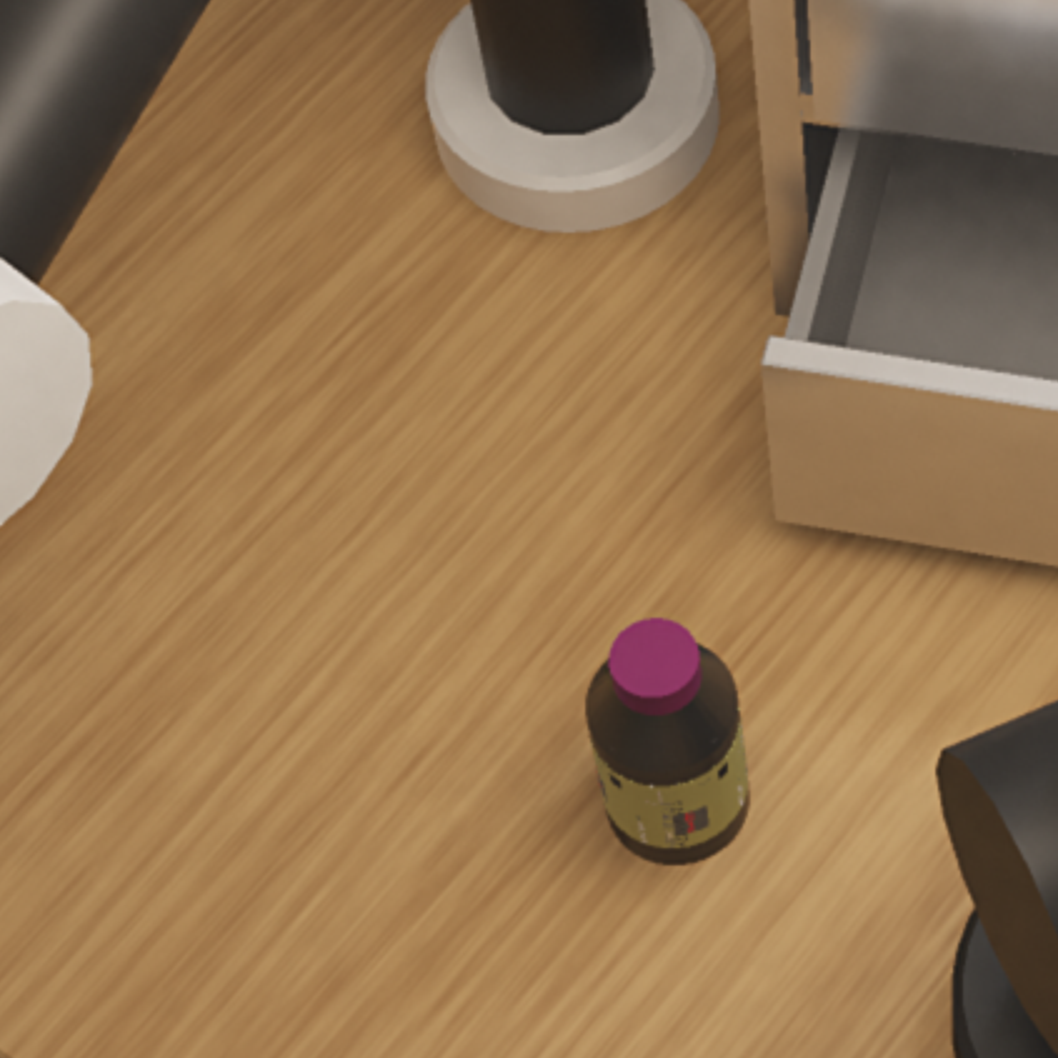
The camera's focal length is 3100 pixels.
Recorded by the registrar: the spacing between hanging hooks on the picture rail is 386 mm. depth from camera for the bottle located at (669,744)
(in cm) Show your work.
Real size ~ 5.1 cm
Edge pixels: (593, 752), (742, 730)
Size in the image = sqrt((742 - 593)**2 + (752 - 730)**2) = 151 px
Depth = focal length * real size / size in the image = 3100 * 5.1 / 151 = 104.7 cm
